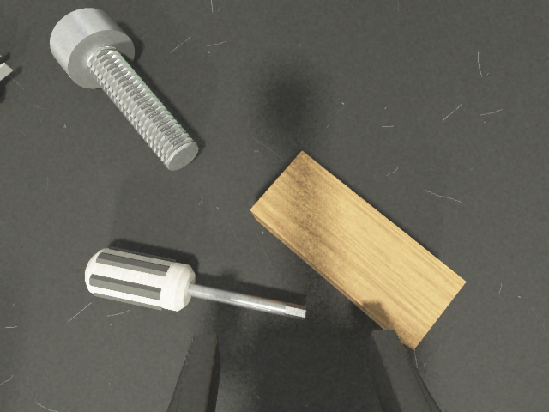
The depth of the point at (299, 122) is 21 cm.
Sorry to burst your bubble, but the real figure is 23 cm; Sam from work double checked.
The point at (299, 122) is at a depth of 23 cm.
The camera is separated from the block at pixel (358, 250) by 18 cm.
